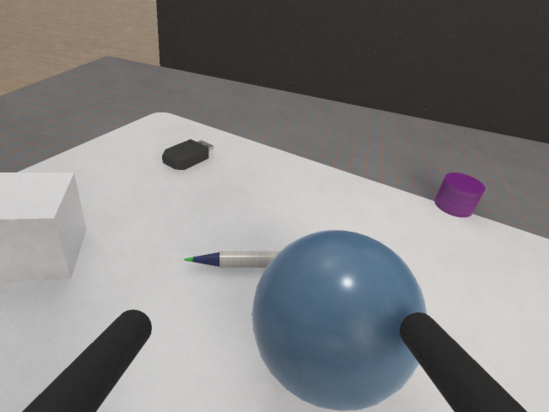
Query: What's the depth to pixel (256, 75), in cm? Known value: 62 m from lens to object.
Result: I think there's been a mix-up: it looks like 62.2 cm, not 62 m.
